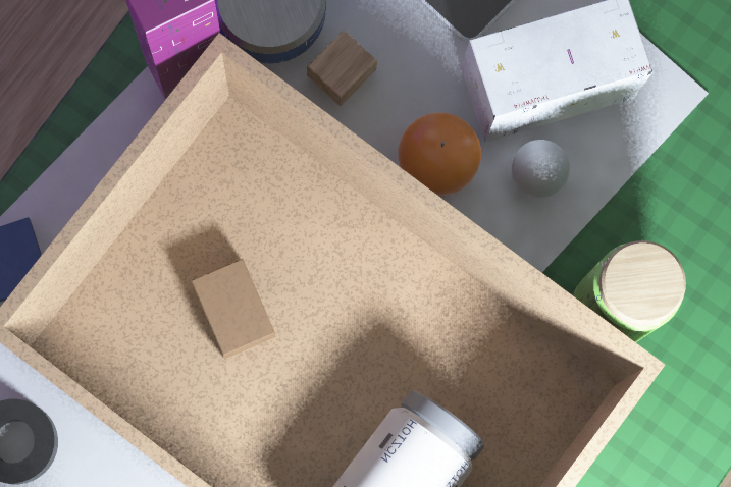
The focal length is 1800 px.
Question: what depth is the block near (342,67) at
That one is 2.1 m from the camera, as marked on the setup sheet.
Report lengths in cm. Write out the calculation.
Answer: Distance ~ 210.0 cm (your figure)
There's nothing to calculate: the depth is 210.0 cm.
